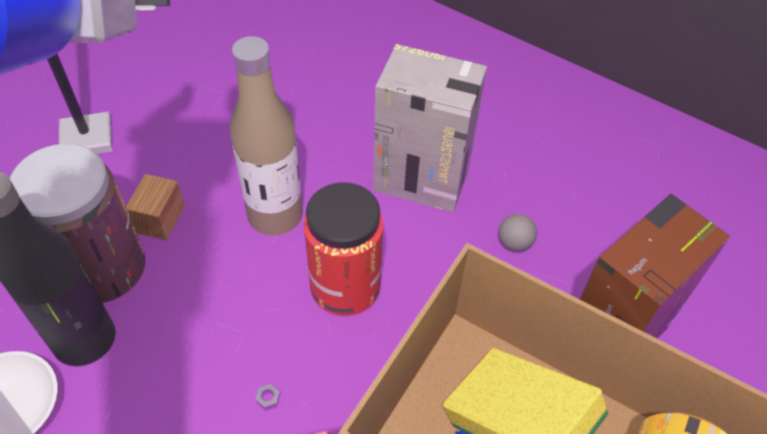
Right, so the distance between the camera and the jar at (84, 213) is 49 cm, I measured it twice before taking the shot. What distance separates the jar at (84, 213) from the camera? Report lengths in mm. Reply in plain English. Based on your figure, 490 millimetres.
